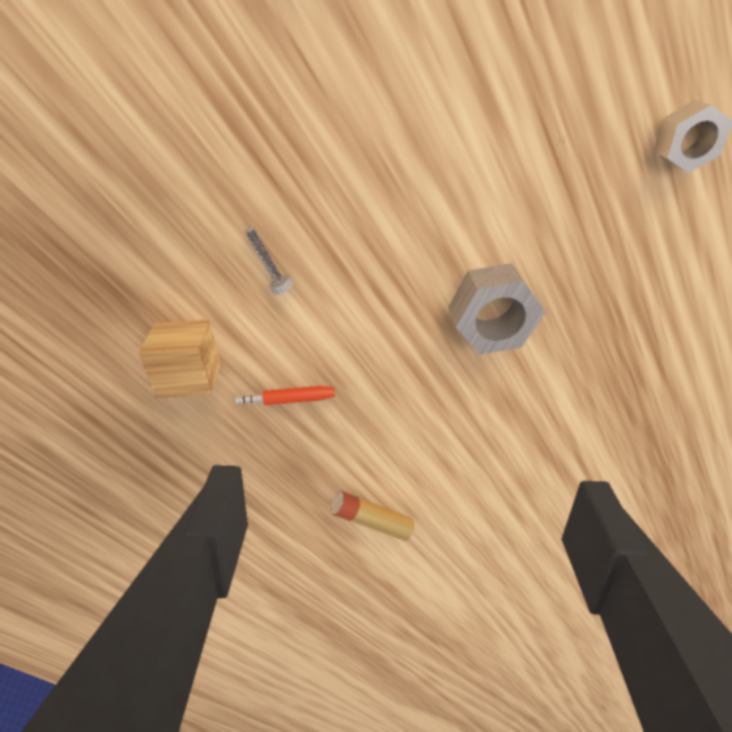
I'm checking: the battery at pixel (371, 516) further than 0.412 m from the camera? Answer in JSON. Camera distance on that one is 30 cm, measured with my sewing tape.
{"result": false}

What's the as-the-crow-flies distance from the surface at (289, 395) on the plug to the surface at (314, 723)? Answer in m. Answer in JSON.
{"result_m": 0.442}

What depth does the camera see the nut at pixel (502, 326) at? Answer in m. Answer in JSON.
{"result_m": 0.231}

